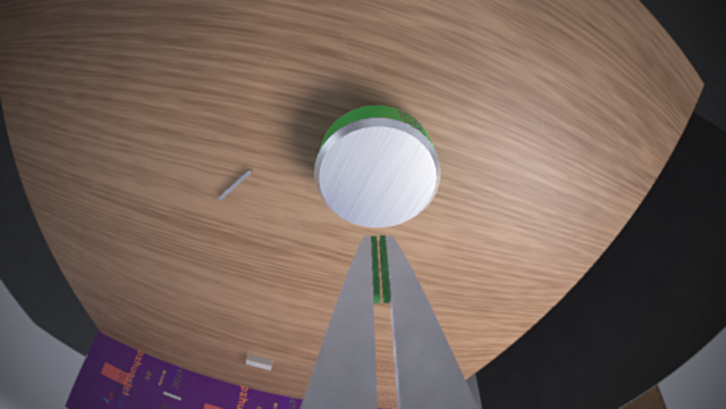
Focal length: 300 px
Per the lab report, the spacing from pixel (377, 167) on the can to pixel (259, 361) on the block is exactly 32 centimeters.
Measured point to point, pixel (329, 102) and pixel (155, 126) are 11.8 centimeters apart.
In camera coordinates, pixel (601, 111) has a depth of 14.9 centimeters.
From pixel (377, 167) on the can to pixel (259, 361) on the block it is 32 centimeters.
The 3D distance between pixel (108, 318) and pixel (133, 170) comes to 34.7 centimeters.
